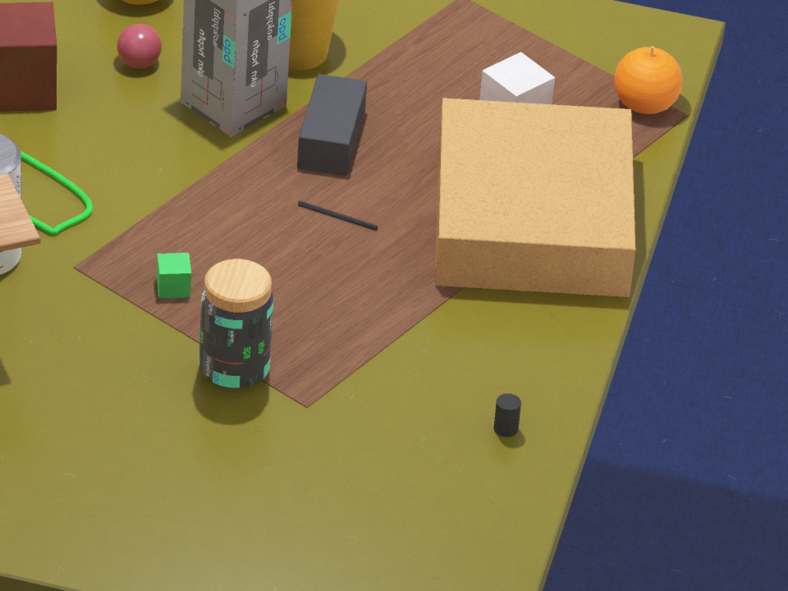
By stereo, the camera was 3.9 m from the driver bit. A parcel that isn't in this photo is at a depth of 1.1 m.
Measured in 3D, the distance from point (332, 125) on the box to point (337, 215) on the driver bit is 0.1 m.
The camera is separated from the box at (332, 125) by 3.9 m.
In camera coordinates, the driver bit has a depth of 3.9 m.
